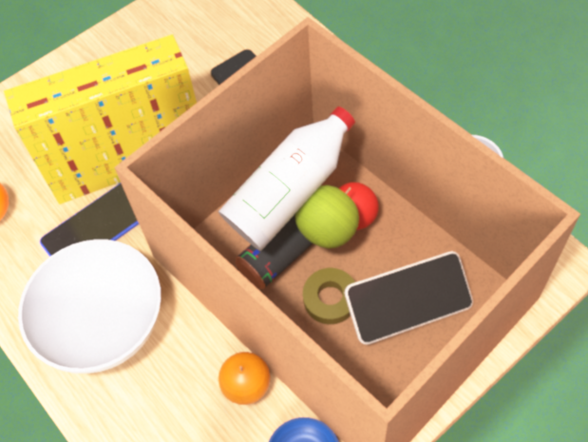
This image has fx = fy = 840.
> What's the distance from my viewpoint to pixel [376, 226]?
That's 112.1 cm.
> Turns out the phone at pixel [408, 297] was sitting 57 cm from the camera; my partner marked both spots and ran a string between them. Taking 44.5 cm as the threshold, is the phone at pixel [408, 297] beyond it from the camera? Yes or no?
yes
